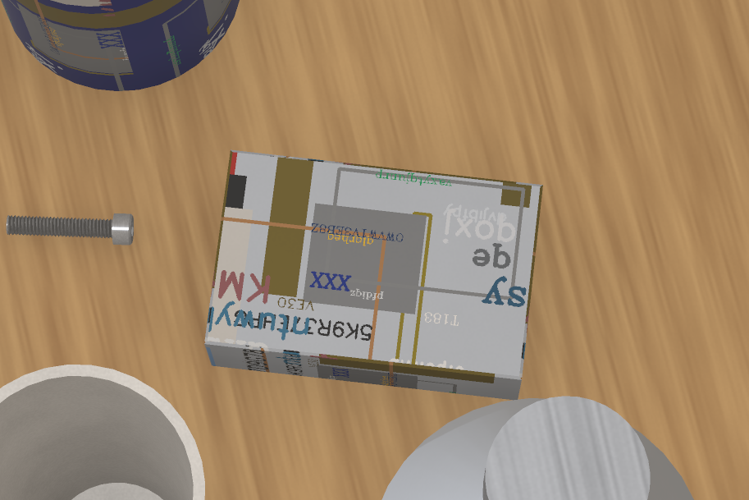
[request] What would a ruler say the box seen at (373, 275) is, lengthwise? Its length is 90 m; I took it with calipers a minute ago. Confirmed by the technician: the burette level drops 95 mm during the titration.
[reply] That 90 m doesn't fit this picture. I'd estimate 90 mm.
